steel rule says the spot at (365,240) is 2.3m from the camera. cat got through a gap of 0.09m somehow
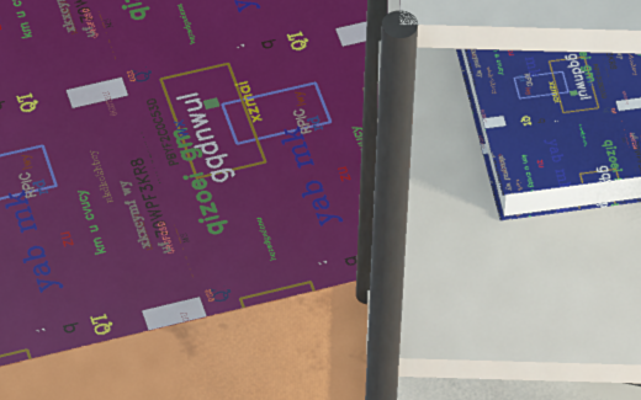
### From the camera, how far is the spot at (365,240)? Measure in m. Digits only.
2.3

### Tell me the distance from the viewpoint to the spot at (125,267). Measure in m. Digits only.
3.34

